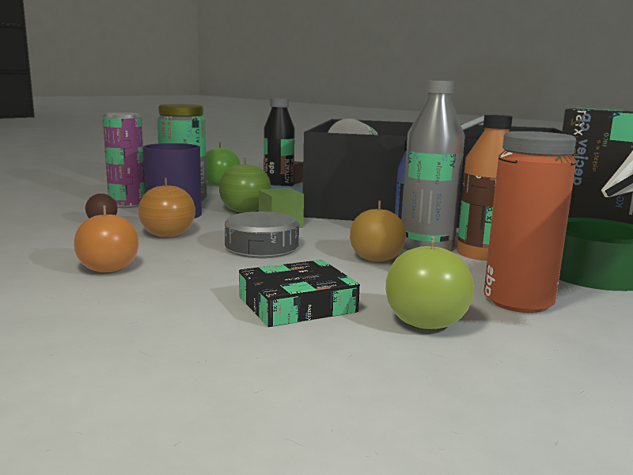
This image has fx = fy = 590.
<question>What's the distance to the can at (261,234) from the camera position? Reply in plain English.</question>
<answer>It's 641 mm away.</answer>
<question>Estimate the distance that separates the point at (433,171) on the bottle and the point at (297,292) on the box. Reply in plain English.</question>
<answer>My estimate is 260 mm.</answer>
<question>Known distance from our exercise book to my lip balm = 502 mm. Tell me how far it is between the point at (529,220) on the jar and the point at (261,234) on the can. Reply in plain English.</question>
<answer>Roughly 279 mm.</answer>
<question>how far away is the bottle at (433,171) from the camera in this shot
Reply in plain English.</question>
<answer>That's 660 mm.</answer>
